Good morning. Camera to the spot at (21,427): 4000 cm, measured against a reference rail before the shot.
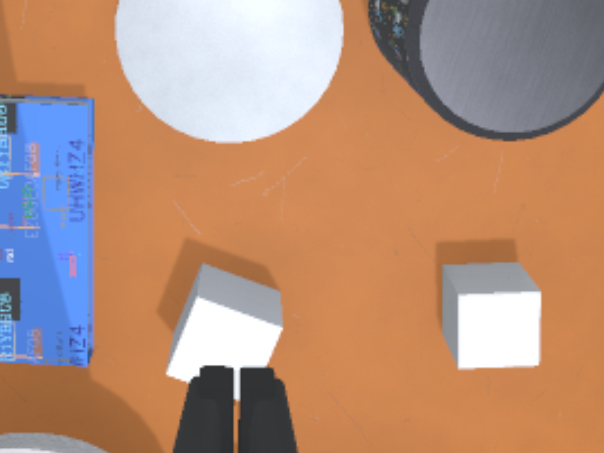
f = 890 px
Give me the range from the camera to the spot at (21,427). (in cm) I think there's been a mix-up: it looks like 46.6 cm, not 4000 cm.
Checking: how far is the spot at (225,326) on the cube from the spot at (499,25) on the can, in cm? 18.5 cm
